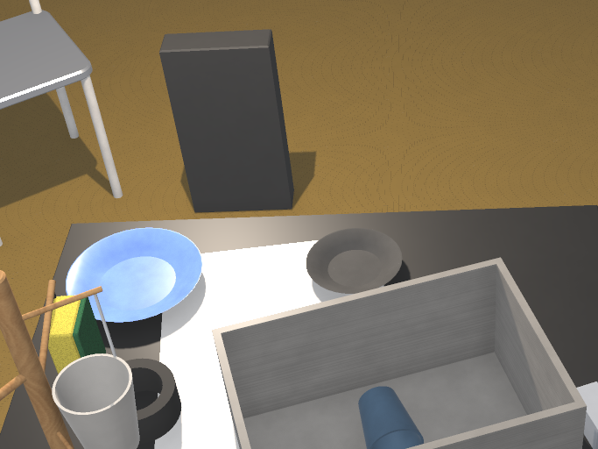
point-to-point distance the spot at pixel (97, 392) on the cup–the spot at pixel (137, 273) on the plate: 524 mm.
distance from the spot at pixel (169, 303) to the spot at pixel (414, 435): 444 mm.
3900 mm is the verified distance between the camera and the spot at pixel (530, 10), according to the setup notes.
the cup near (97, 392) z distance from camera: 1161 mm.
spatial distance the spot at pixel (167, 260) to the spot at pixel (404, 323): 452 mm.
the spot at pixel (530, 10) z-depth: 3900 mm.
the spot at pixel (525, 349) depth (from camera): 1322 mm.
